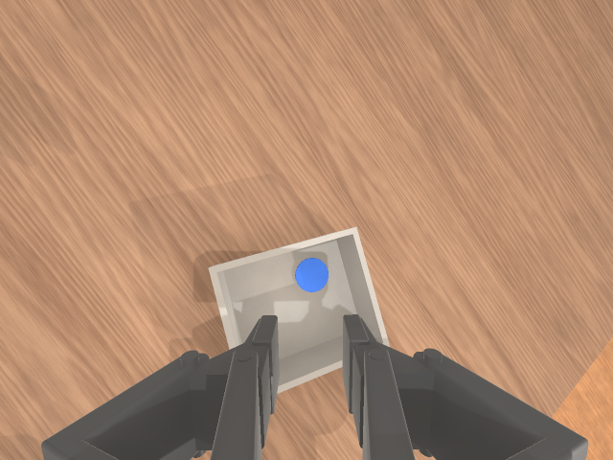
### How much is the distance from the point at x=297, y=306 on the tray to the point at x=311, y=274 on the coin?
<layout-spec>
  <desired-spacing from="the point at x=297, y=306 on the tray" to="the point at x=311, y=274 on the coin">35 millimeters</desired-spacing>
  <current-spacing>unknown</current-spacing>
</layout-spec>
26 millimeters

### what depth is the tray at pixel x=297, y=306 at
189 millimeters

